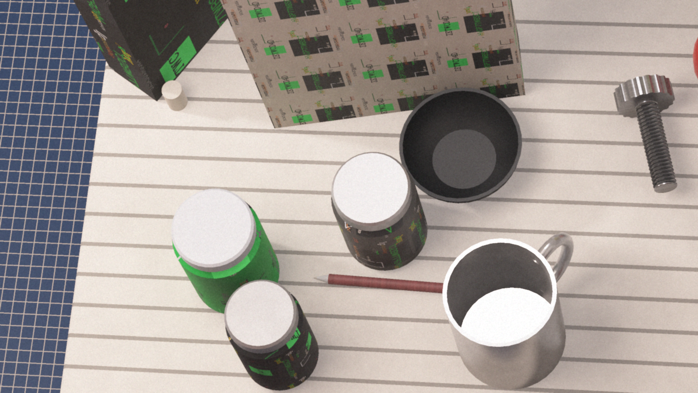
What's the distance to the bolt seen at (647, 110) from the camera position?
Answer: 2.19 metres
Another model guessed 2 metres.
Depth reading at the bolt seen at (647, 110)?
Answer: 2.19 metres
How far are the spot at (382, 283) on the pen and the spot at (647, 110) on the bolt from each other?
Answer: 0.26 metres
